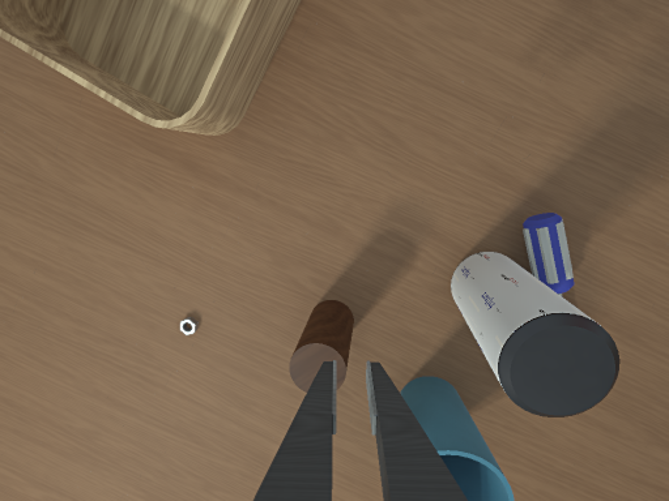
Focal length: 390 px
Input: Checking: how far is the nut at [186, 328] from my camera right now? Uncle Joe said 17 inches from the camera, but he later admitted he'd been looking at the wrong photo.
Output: About 13.5 inches
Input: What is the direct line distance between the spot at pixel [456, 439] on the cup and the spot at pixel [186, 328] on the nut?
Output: About 9.2 inches
